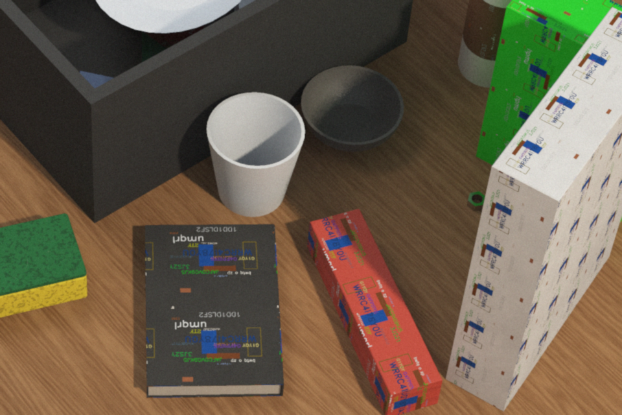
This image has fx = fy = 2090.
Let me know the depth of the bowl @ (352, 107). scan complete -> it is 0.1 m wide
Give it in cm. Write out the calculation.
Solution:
Actual span = 10.0 cm (your figure)
Edge pixels: (302, 108), (403, 108)
Span in pixels = 403 − 302 = 101 px
Distance from the camera = focal length × actual span / span in pixels = 2090 × 10.0 / 101 = 206.9 cm
